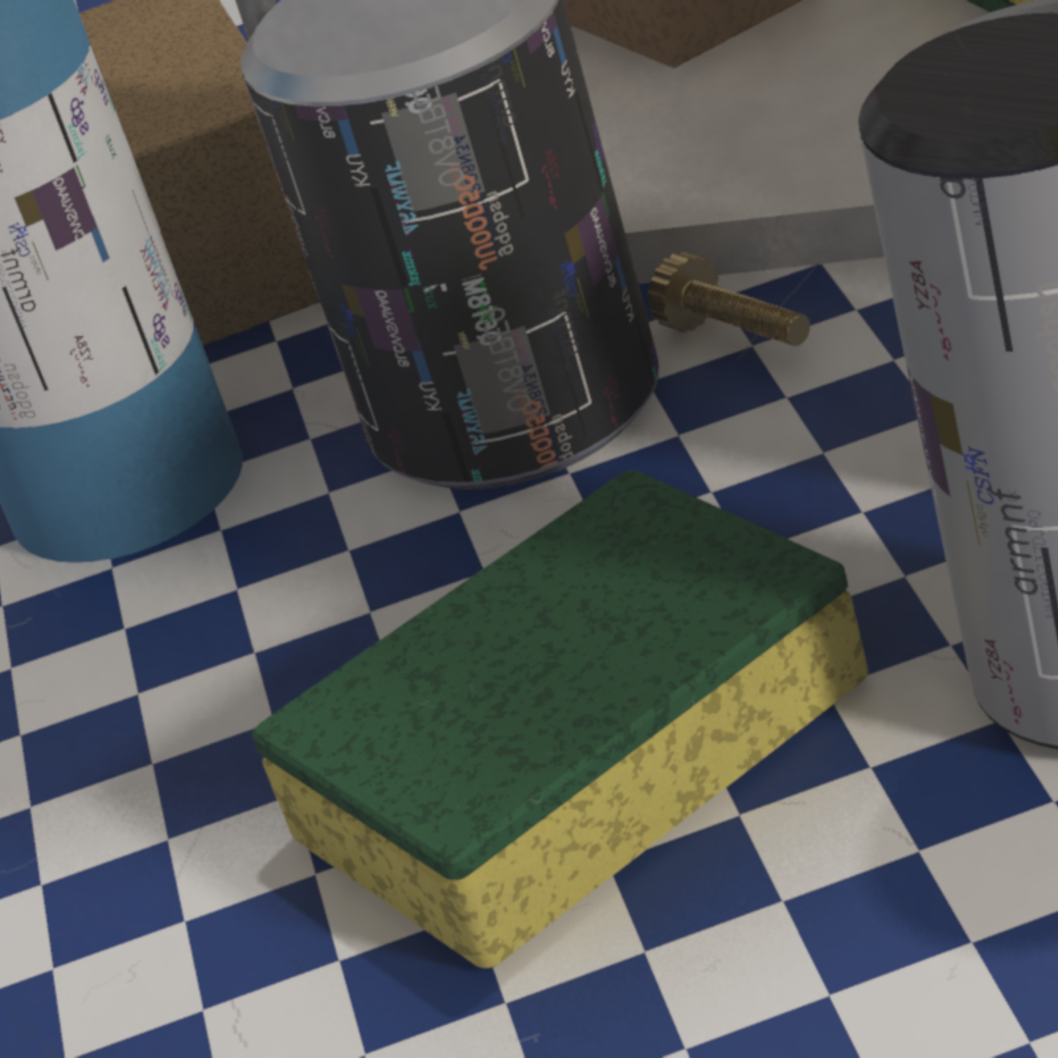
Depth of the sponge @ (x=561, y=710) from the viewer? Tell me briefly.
53 centimetres, roughly.
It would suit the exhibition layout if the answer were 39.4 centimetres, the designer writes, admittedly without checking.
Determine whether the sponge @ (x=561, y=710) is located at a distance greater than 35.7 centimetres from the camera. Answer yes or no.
Yes.
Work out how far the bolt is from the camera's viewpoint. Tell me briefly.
Approximately 68.1 centimetres.
